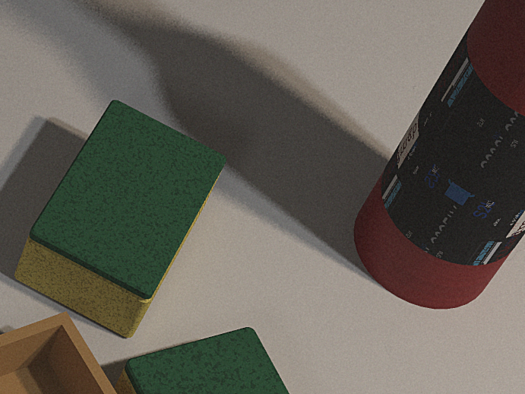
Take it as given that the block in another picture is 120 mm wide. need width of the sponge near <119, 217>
Width-wise, the sponge near <119, 217> comes in at 65 mm.
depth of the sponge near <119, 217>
The distance between the lens and the sponge near <119, 217> is 894 mm.
